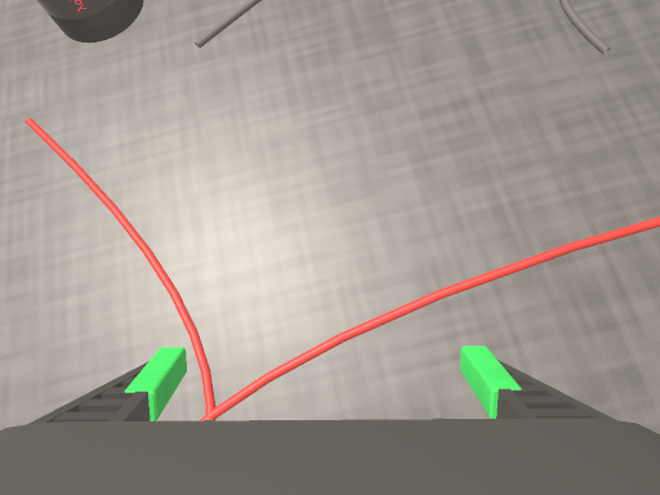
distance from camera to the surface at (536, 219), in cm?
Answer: 18.2cm.
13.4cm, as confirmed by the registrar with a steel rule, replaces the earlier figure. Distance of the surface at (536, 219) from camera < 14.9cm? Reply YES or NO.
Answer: YES.
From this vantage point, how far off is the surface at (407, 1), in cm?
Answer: 16.7cm.
